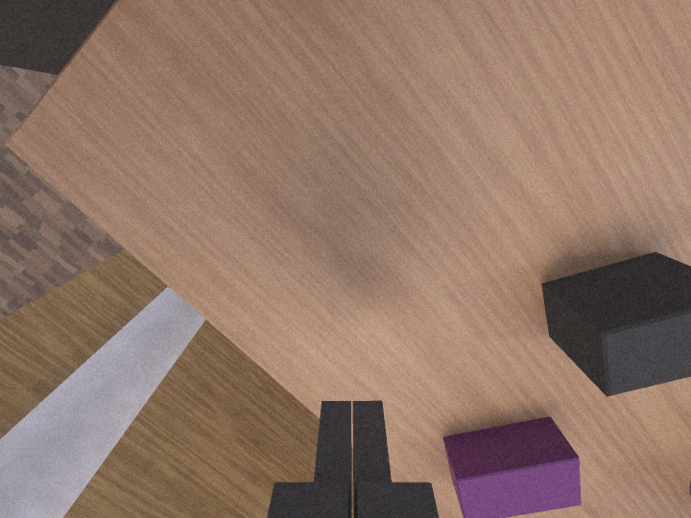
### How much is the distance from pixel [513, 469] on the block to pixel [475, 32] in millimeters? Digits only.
212

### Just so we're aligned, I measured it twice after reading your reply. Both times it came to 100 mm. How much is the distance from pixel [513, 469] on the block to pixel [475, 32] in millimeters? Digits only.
100

